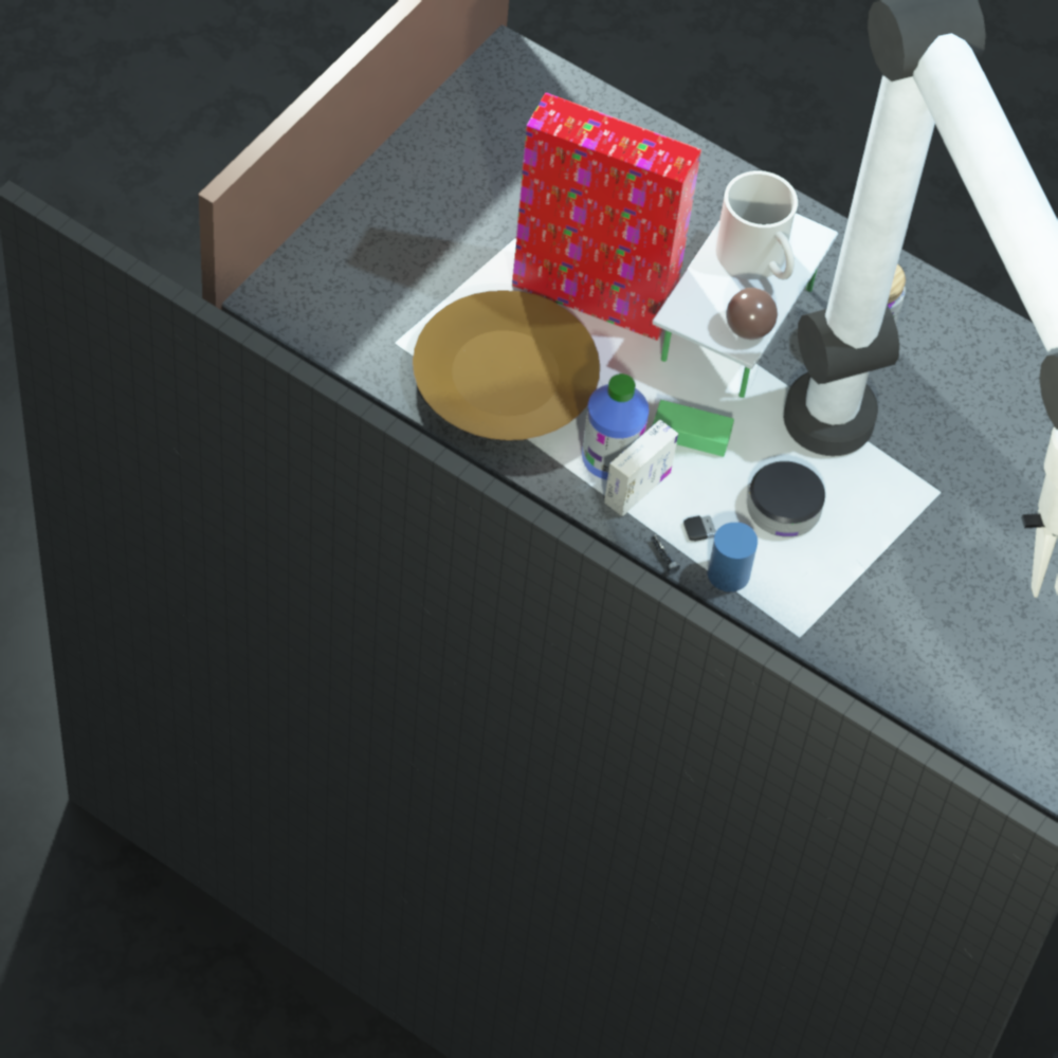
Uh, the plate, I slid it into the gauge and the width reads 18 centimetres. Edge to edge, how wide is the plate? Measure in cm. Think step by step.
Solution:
Actual size ≈ 18.0 cm (your figure)
No estimate is needed, so the answer is 18.0 cm.
